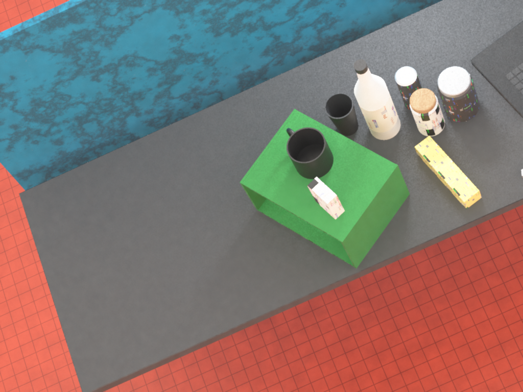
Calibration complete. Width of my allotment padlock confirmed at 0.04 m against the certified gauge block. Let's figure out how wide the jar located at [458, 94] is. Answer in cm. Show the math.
Distance ≈ 382.4 cm
Opposite edges: (441, 99), (474, 88)
Span in pixels = √((474 - 441)² + (99 - 88)²) = 35 px
Focal length ≈ 1640 px
Real span = distance × span in pixels / focal length = 382.4 × 35 / 1640 = 8.2 cm
